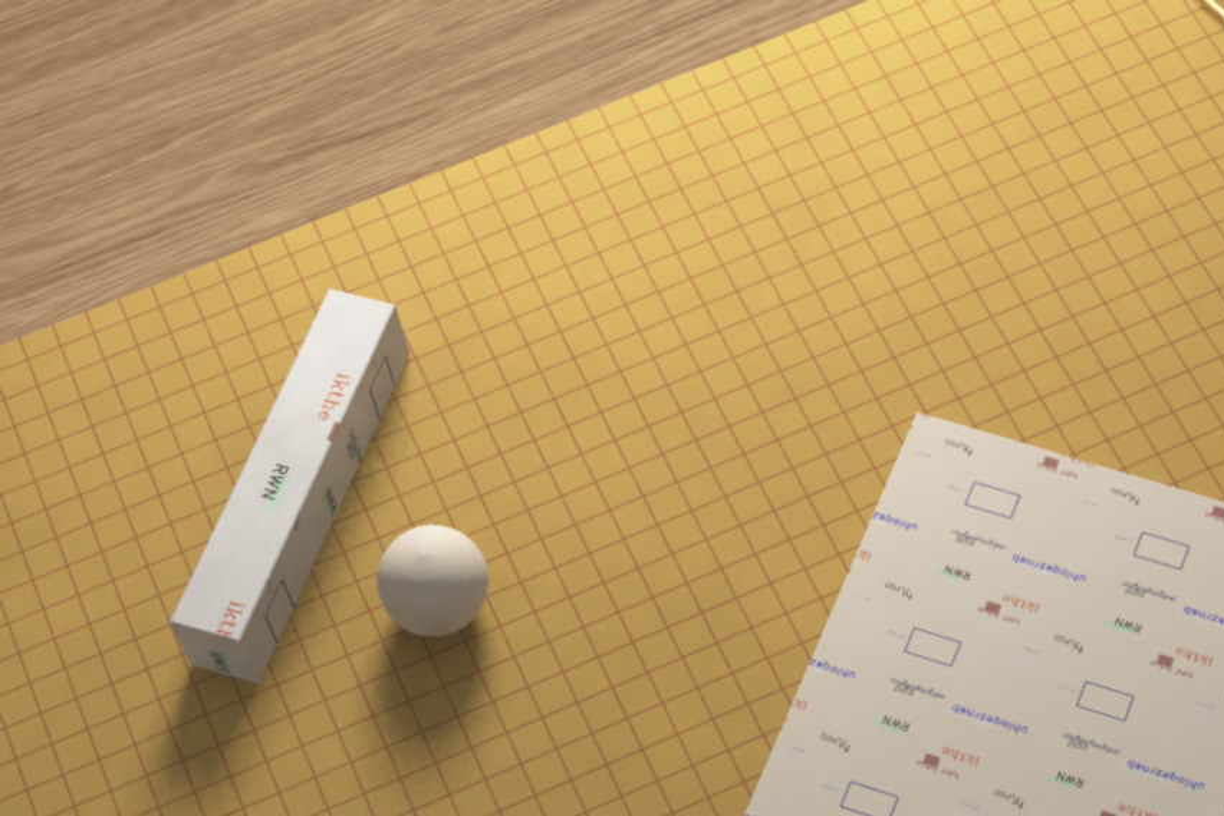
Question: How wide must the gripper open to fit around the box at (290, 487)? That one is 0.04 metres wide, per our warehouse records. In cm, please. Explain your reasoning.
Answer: True size = 4.0 cm, as given
Answer: 4.0 cm
